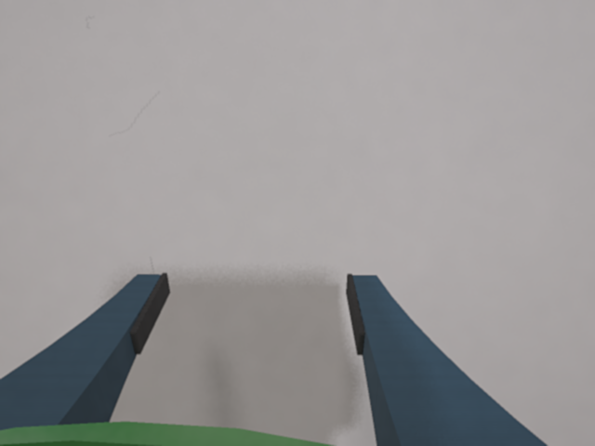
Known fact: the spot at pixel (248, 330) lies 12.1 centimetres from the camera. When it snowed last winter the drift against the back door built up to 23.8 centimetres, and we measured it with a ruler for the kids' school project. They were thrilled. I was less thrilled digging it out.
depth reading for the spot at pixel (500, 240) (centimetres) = 10.9
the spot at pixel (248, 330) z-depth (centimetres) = 12.1
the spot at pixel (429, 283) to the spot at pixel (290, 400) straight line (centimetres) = 6.1
